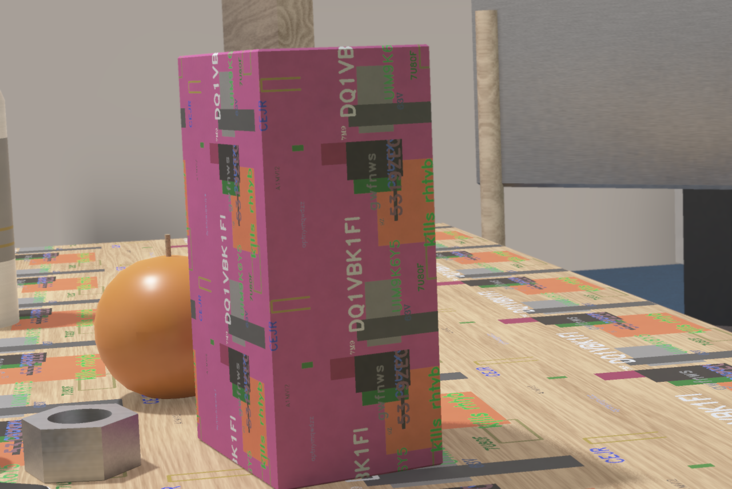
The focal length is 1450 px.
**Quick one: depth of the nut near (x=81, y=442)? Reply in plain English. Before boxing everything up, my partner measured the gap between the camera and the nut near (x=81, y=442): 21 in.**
That's given as 21 in.

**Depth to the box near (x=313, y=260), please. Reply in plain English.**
Depth: 20 in.

